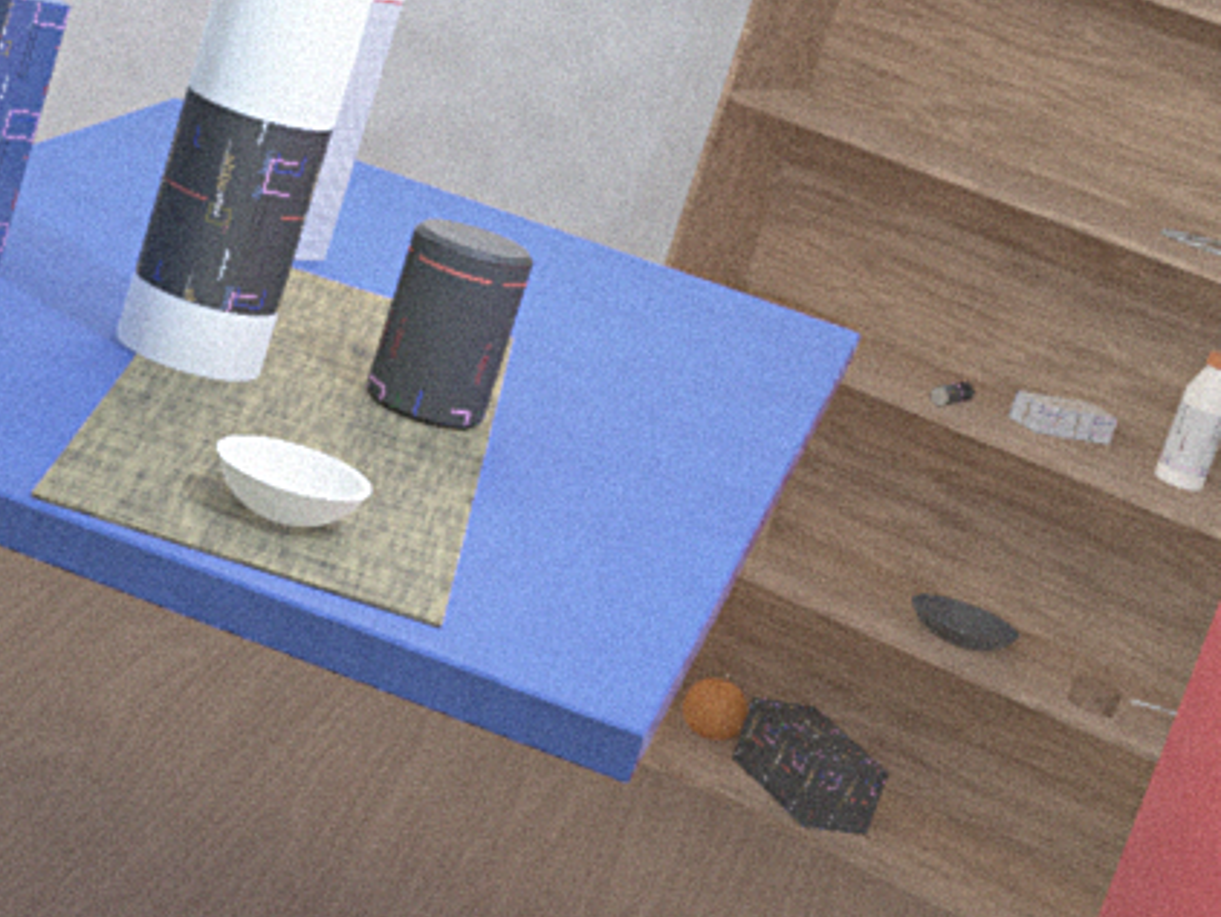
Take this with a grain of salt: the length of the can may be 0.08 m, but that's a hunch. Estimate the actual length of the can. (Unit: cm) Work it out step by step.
Distance from the camera ≈ 188.4 cm
Edge pixels: (417, 421), (479, 229)
Span in the image = √((479 - 417)² + (421 - 229)²) = 202 px
Focal length ≈ 3190 px
Physical span = distance from the camera × span in the image / focal length = 188.4 × 202 / 3190 = 11.9 cm
